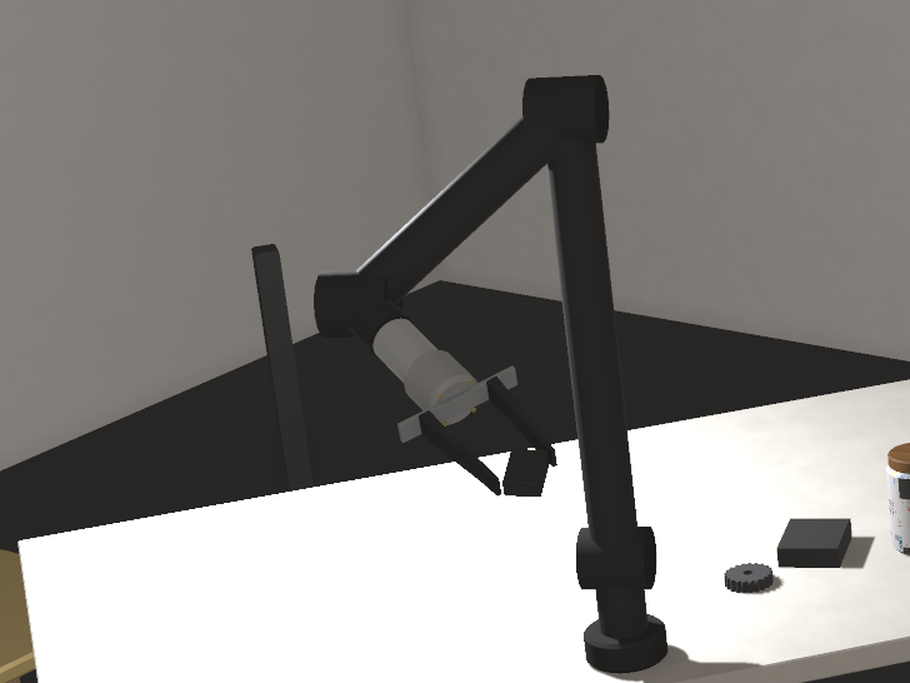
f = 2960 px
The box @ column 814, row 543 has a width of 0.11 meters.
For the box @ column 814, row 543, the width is 0.11 meters.
